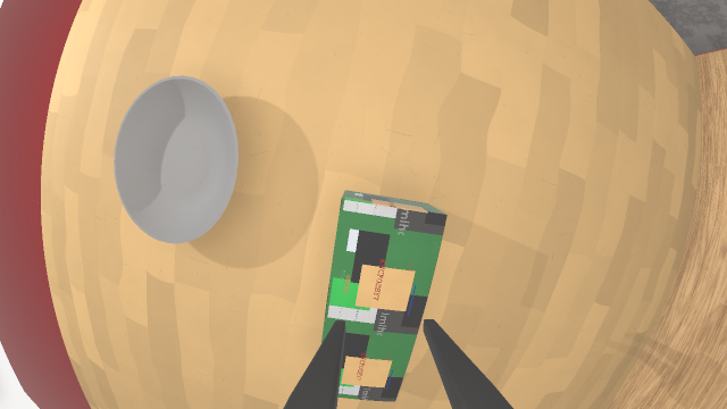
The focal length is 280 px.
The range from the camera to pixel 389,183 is 252 mm.
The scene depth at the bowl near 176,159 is 239 mm.
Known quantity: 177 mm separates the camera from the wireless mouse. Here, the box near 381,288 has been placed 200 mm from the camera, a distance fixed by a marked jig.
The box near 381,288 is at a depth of 200 mm.
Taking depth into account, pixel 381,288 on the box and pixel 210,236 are 177 mm apart.
